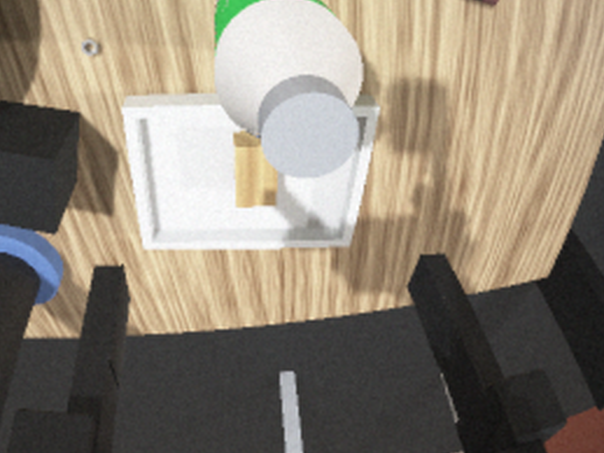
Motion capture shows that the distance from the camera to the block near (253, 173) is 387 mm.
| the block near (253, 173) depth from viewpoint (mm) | 387 |
